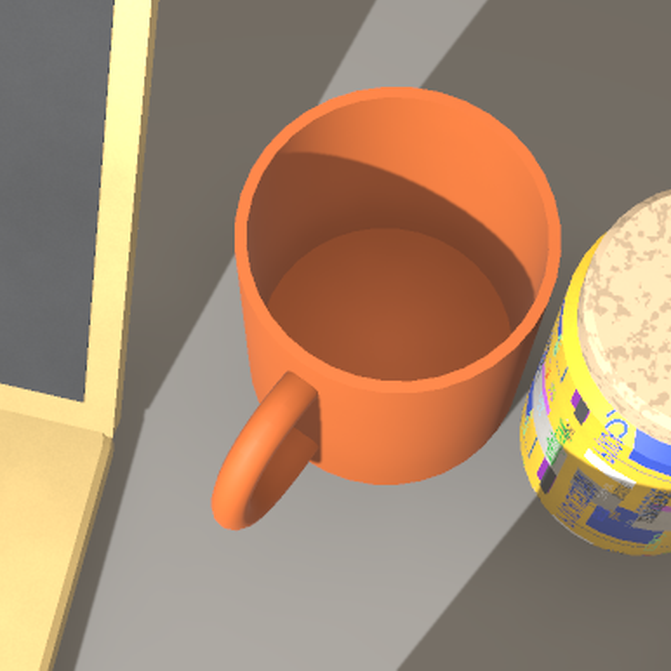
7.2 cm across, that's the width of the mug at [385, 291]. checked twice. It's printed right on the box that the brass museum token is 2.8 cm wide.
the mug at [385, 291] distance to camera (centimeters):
56.1
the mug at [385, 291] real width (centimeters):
7.2
